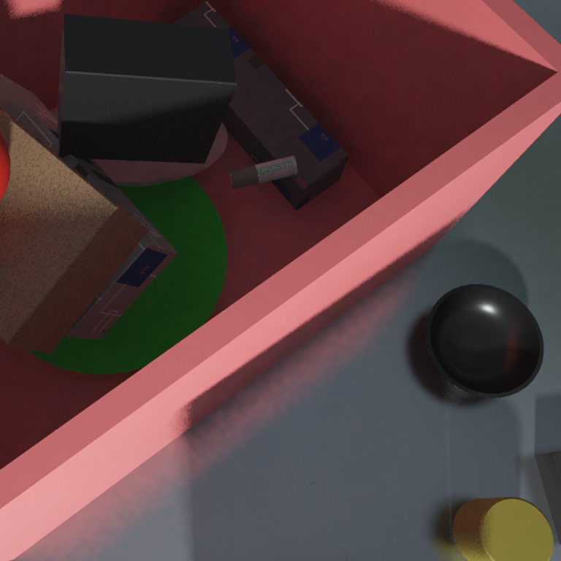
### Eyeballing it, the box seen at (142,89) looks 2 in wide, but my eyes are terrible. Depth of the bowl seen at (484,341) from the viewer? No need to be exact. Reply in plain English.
The range from the camera to the bowl seen at (484,341) is 20 in.

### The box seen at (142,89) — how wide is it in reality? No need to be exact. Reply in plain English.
The width across the box seen at (142,89) works out to 4 in.

